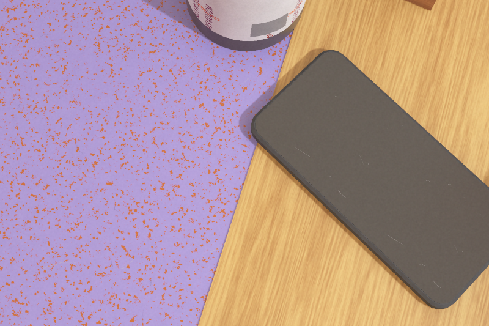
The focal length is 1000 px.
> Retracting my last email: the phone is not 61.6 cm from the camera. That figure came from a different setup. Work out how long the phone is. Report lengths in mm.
around 141 mm
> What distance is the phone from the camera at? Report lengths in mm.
Close to 528 mm.
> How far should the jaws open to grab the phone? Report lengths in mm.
Probably around 69 mm.
